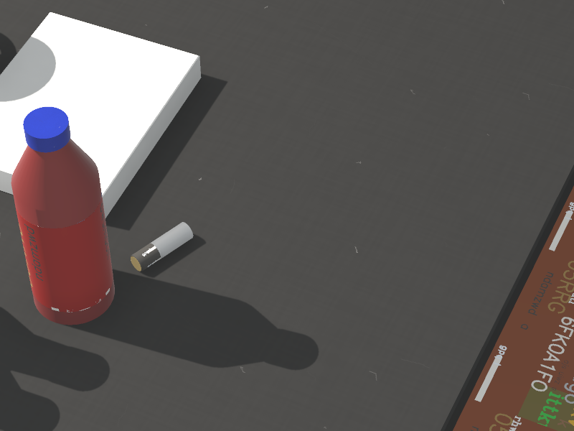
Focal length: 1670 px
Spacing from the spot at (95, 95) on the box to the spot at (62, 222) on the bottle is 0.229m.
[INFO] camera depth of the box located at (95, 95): 1.34m
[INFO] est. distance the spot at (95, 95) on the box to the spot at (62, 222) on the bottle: 0.229m
